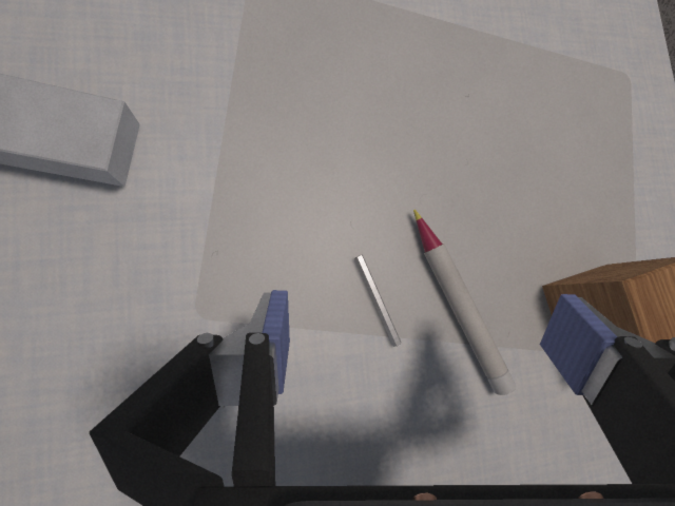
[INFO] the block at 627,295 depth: 18.8 cm
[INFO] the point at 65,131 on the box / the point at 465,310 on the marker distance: 22.9 cm
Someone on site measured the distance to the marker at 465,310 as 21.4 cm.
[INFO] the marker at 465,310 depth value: 21.4 cm
